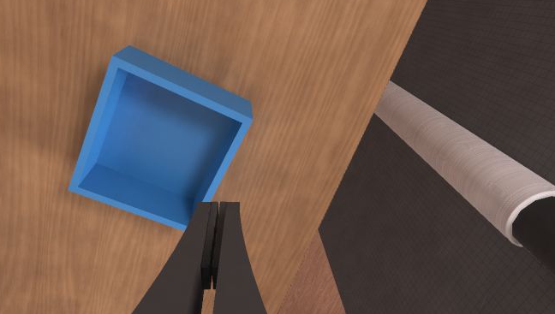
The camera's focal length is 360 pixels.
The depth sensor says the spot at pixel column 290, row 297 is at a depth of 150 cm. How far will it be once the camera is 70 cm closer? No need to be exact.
80 cm
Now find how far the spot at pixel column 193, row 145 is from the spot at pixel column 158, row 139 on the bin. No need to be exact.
about 4 cm
